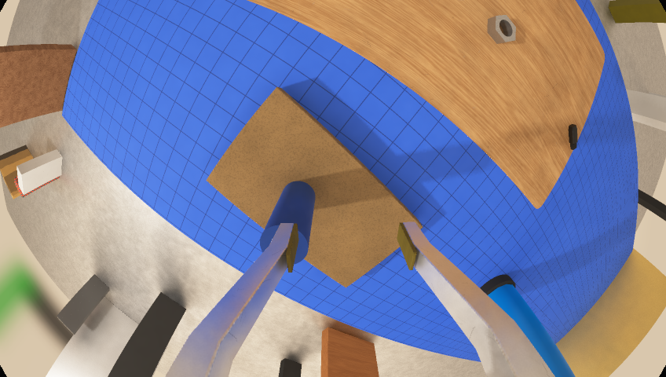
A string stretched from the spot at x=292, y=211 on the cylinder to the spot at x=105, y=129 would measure 32cm.
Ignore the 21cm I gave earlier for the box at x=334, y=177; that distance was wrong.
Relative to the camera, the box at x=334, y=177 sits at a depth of 23cm.
